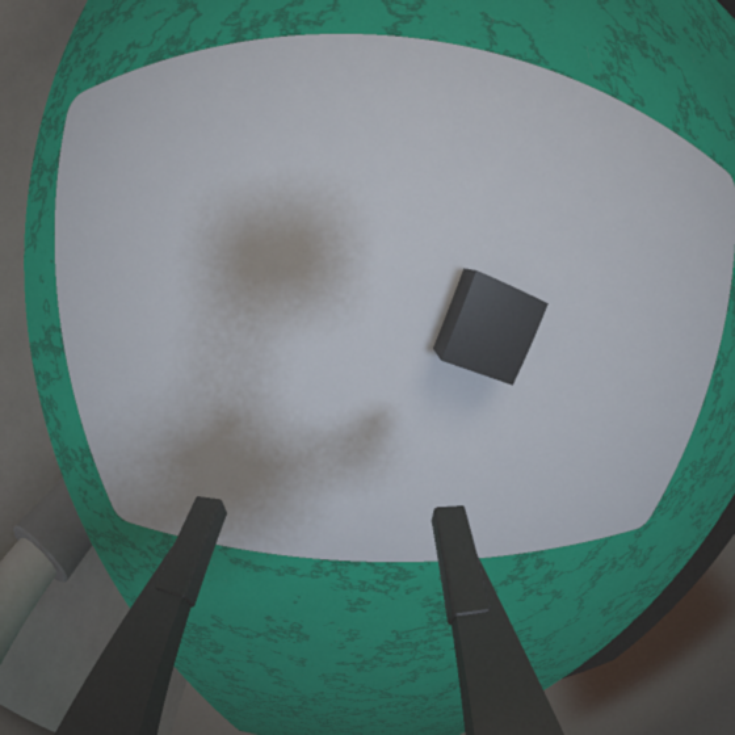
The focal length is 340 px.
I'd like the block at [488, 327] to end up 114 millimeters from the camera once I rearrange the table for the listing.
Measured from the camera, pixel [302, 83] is 107 millimeters away.
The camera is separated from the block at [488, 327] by 127 millimeters.
